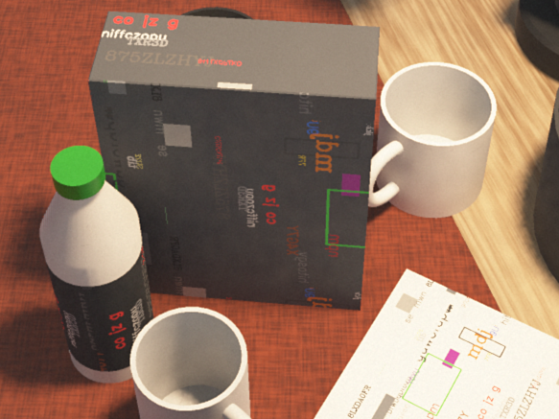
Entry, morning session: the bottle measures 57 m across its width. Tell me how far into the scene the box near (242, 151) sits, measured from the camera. About 703 mm from the camera.
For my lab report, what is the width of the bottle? That 57 m doesn't fit this picture. I'd estimate 57 mm.
